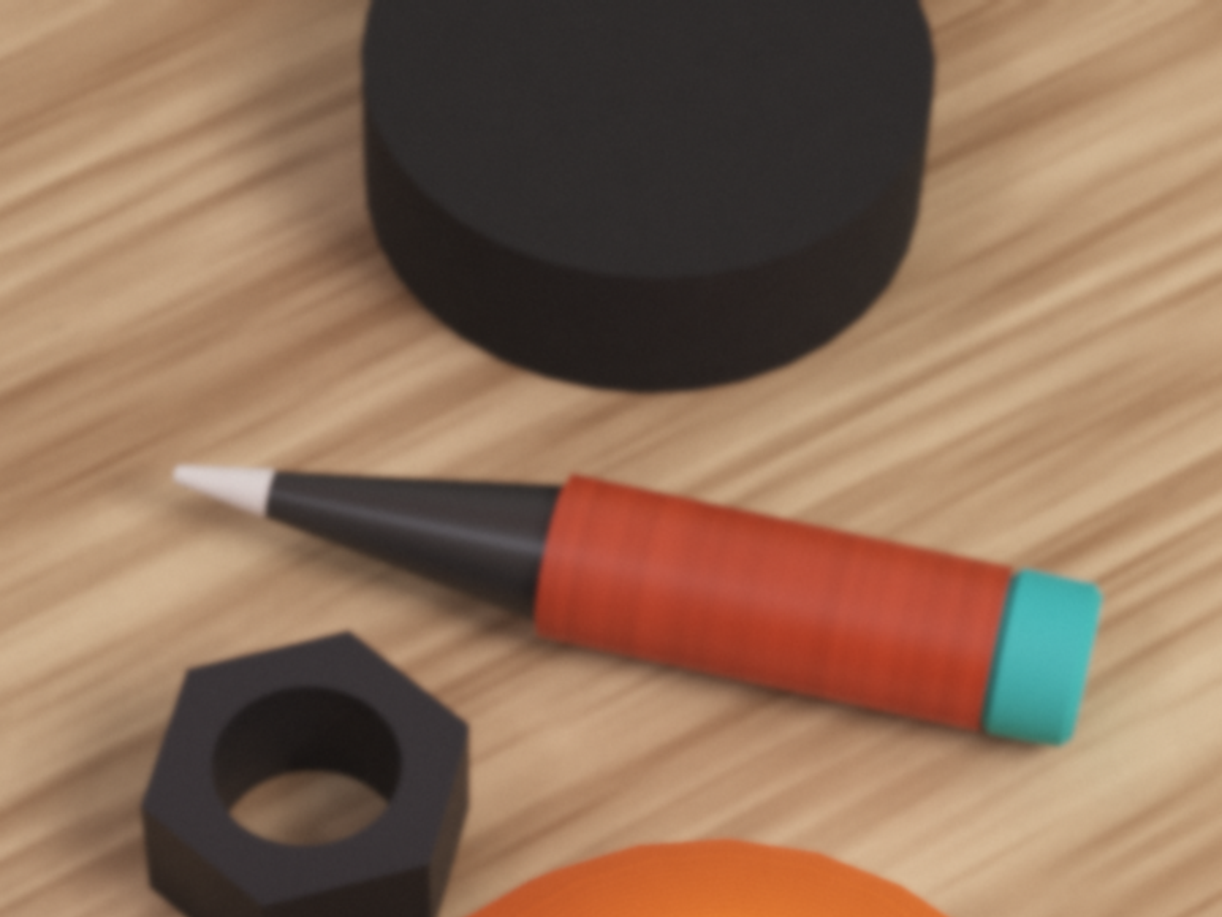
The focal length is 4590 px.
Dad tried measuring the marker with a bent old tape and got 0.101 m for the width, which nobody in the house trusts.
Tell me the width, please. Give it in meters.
0.015
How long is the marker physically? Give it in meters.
0.086
